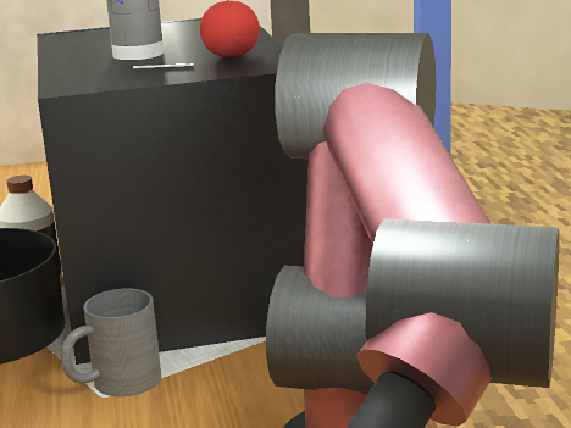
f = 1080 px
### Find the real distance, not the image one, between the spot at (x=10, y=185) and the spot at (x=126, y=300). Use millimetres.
270 mm

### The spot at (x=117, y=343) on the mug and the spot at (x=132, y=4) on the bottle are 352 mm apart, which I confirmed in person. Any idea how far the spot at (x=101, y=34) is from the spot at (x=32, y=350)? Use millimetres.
386 mm

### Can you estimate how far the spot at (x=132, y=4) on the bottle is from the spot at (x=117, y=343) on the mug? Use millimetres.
352 mm

